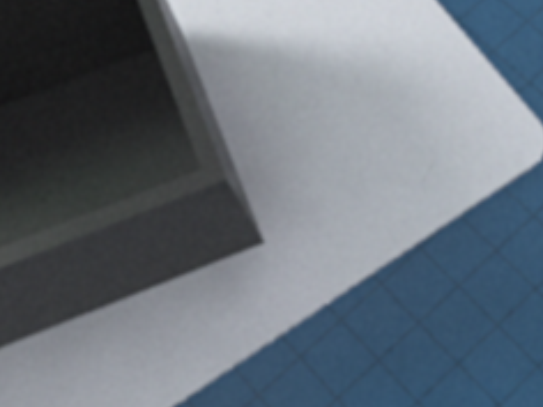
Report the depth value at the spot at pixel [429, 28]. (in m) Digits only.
0.296
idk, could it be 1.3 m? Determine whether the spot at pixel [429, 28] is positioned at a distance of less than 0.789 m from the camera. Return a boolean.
True
